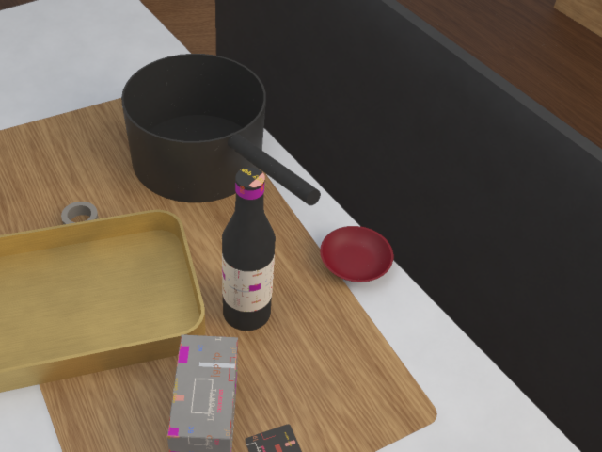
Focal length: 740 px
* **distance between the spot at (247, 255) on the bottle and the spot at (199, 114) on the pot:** 43.5 cm.
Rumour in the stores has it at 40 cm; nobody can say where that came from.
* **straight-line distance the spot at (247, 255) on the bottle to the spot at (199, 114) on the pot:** 43.5 cm.
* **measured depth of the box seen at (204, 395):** 76 cm.
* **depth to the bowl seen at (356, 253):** 100.1 cm.
